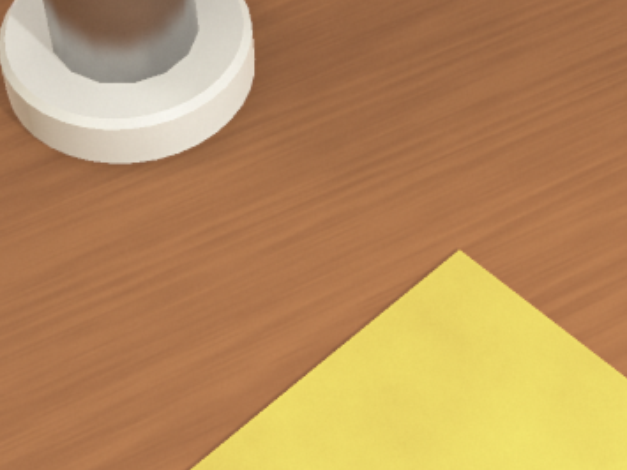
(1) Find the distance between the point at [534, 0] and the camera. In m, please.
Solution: About 1.151 m
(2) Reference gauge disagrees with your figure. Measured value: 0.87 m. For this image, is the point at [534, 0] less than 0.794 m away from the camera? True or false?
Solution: False
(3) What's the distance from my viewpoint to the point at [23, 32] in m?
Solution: About 0.833 m
